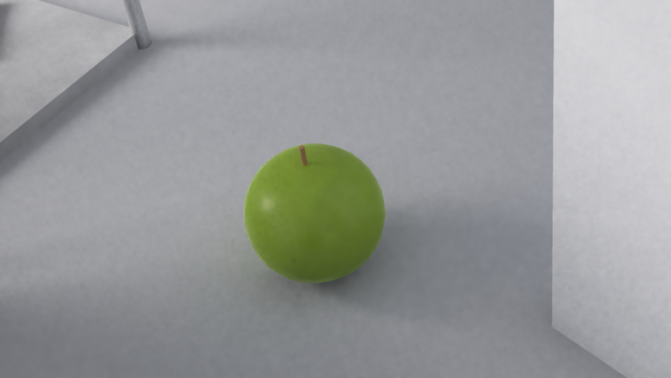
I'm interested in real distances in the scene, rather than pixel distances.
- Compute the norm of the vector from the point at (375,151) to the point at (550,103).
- around 0.103 m
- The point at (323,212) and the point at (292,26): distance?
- around 0.243 m
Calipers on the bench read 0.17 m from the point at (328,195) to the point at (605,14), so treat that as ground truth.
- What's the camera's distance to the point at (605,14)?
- around 0.356 m
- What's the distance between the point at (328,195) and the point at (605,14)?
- 0.17 m
